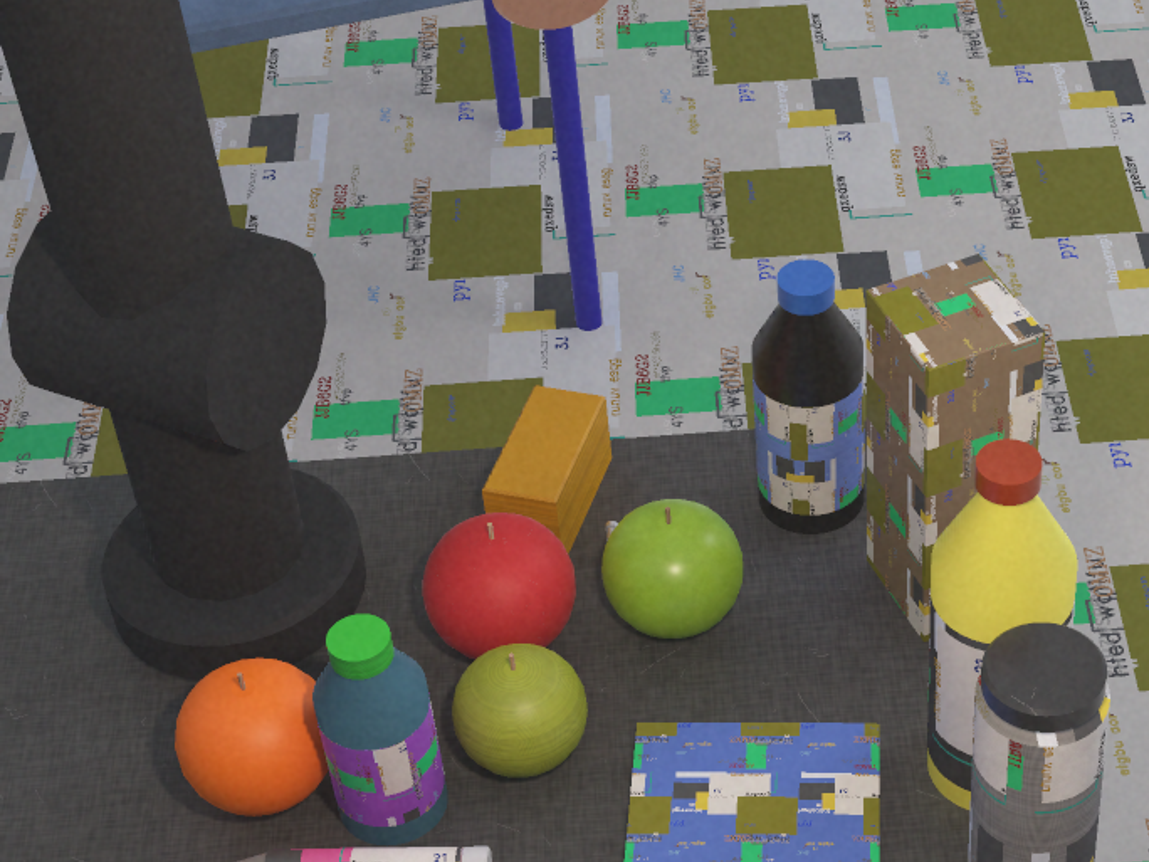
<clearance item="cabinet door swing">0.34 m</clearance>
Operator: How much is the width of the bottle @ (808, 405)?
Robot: That'd be about 0.06 m.
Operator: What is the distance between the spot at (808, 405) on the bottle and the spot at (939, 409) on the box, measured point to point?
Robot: ~0.12 m
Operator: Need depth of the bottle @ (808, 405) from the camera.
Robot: That's 1.31 m.
